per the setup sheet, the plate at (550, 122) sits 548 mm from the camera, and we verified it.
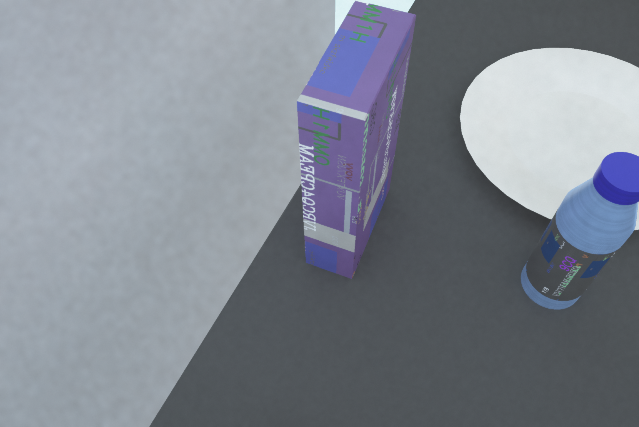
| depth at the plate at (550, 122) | 548 mm. |
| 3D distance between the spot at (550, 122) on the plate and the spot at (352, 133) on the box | 302 mm. |
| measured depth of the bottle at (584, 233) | 367 mm. |
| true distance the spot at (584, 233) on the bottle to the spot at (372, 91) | 164 mm. |
